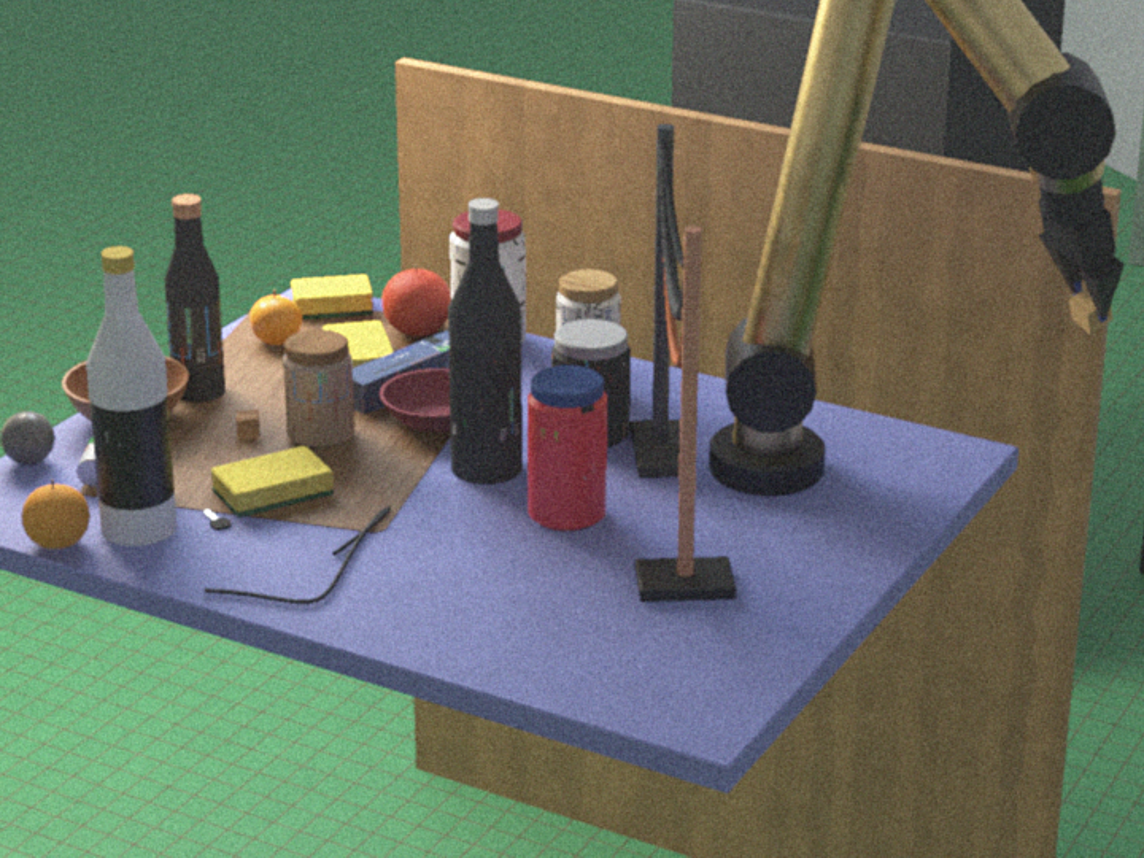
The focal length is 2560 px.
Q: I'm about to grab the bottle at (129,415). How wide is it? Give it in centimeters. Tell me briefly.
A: Somewhere near 7 cm.
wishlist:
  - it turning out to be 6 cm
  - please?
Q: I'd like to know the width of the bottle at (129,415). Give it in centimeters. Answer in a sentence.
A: It measures about 7 cm.
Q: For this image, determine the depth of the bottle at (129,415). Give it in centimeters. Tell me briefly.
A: Roughly 250 cm from the viewpoint.
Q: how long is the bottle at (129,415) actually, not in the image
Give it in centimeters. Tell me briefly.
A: Maybe 31 cm.
